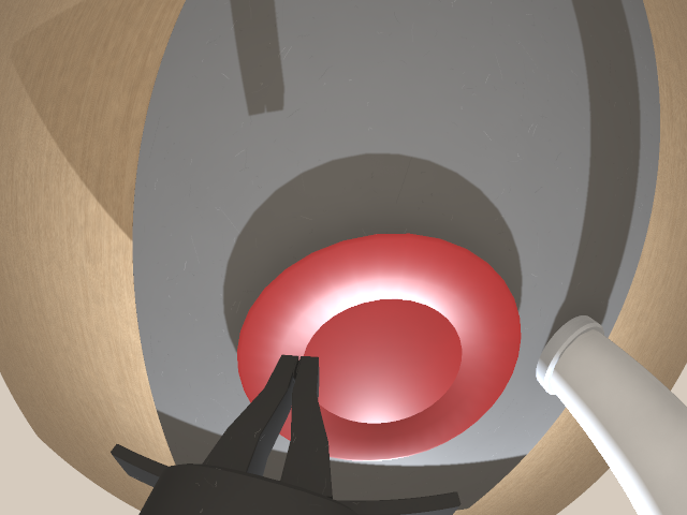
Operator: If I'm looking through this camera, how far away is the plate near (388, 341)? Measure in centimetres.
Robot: 19.8 centimeters
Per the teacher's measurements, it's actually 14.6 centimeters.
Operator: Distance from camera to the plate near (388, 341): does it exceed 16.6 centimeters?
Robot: No
